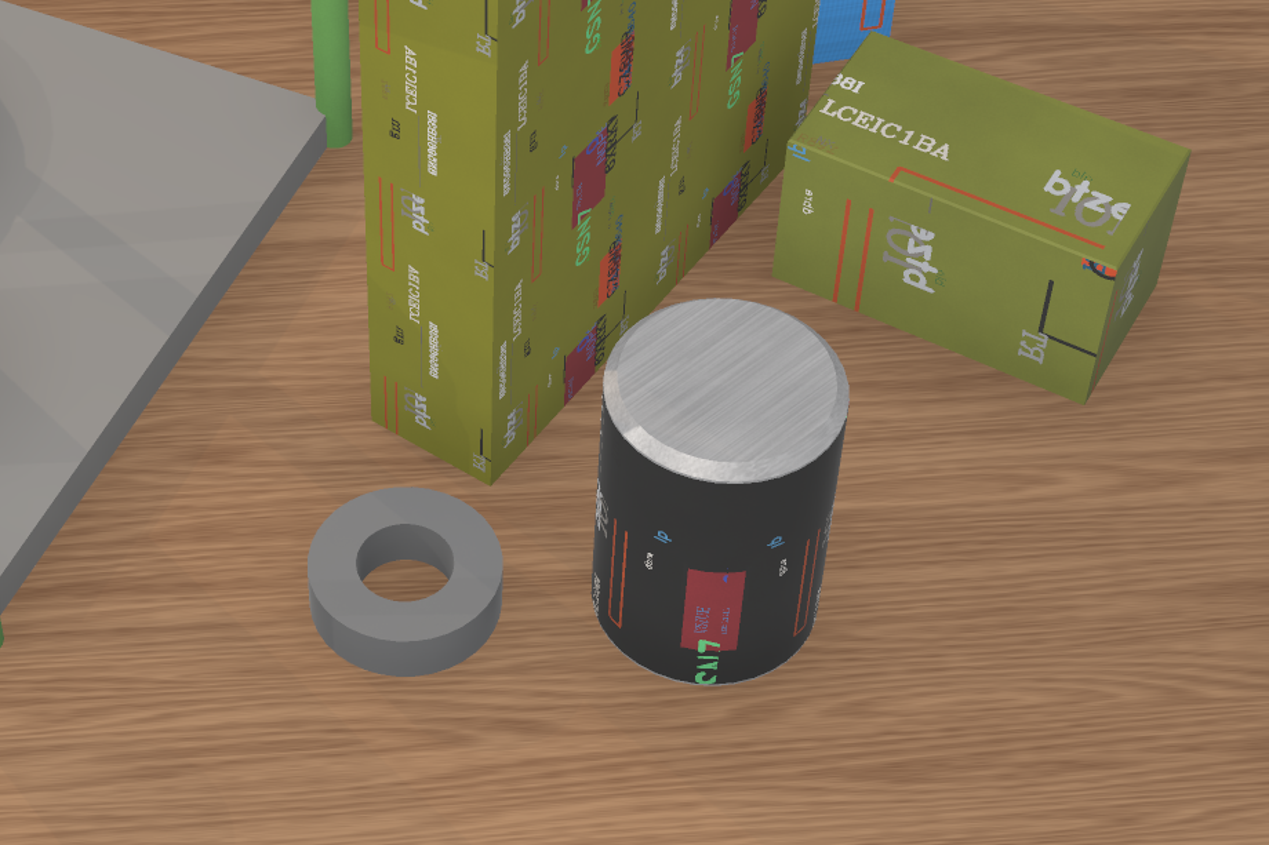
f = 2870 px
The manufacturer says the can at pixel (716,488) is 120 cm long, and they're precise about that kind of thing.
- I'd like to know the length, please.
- Roughly 125 mm. The 120 cm figure must have the wrong number or unit.
